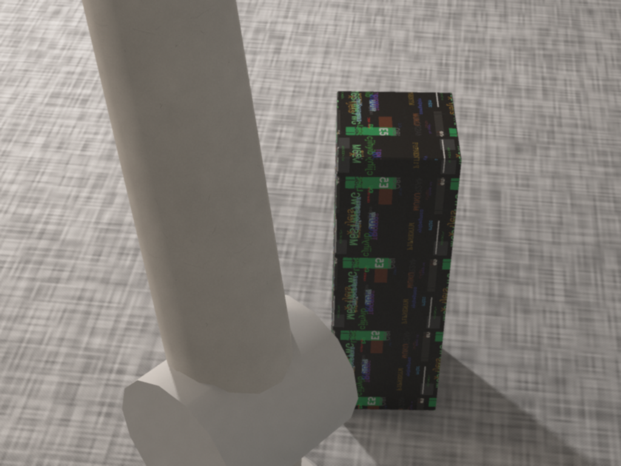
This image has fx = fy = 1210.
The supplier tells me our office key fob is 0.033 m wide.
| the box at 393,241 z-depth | 0.74 m |
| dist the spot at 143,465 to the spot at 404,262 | 0.219 m |
